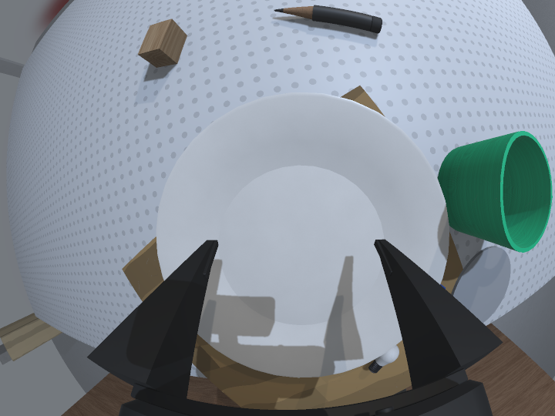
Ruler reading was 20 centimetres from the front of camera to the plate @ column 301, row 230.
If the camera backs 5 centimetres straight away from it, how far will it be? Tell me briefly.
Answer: Going by the figure you gave, it's 25 centimetres.
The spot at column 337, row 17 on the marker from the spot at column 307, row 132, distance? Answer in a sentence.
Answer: From the spot at column 337, row 17 on the marker to the spot at column 307, row 132 it is 14.4 centimetres.
